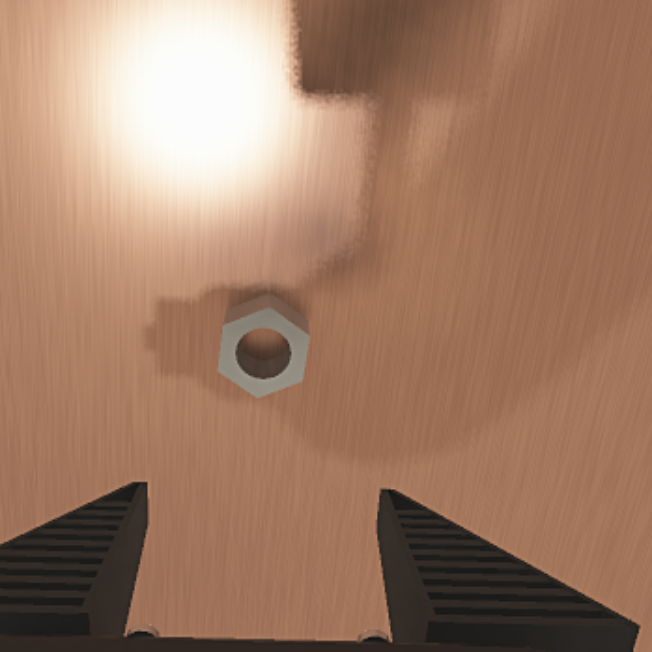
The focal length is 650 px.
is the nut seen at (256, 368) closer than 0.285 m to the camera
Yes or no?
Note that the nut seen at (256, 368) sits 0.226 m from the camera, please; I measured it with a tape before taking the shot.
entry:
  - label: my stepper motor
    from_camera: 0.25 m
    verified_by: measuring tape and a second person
yes
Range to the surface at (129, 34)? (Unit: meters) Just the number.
0.192
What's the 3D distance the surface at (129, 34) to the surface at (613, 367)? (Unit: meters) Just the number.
0.202
